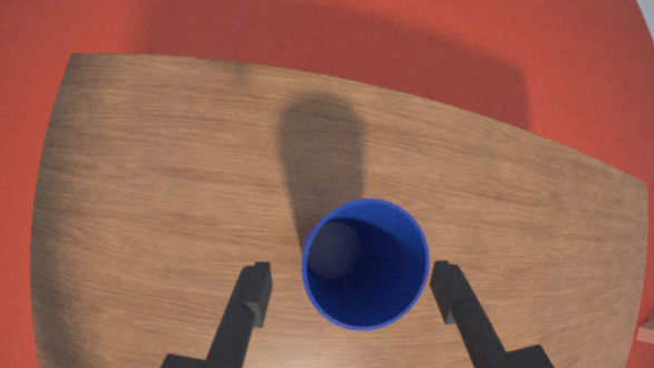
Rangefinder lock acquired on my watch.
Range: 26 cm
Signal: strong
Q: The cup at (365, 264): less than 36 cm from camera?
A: Yes
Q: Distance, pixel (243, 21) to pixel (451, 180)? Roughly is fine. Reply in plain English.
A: Just about 97 cm.
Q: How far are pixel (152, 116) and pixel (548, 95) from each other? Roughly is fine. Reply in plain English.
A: Somewhere around 170 cm.
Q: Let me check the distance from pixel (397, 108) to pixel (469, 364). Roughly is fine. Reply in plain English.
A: ~35 cm
